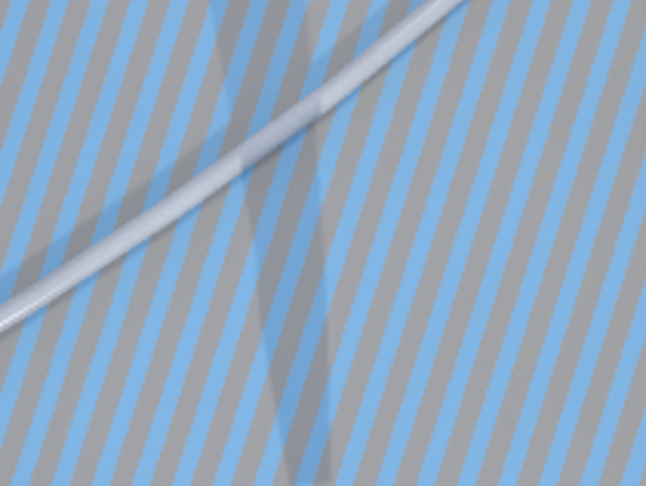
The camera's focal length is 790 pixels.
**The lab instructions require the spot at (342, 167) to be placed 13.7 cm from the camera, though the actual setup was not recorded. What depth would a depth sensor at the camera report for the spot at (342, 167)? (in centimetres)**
about 18.1 centimeters

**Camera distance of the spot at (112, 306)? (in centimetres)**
about 17 centimeters

